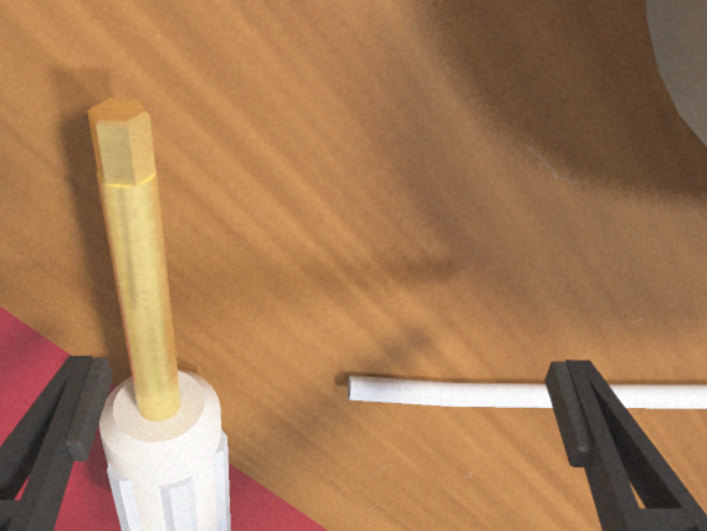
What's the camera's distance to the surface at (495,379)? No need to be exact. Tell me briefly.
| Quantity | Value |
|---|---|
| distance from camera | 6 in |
No need to estimate: it's 6 in.
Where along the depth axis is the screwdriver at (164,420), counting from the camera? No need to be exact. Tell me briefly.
Depth: 5 in.
